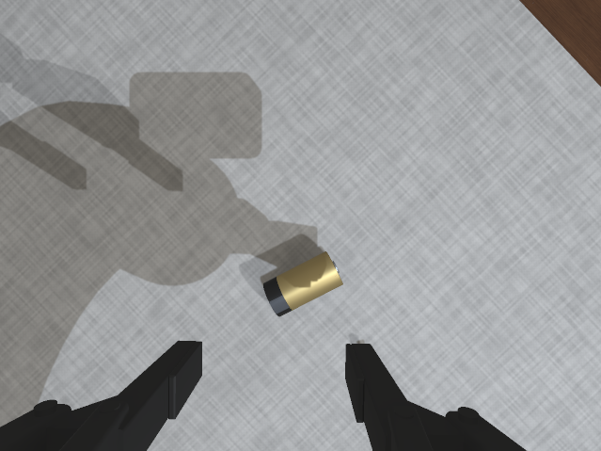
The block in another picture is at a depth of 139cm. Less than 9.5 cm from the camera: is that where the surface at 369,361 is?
no
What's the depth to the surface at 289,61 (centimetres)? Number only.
24.4
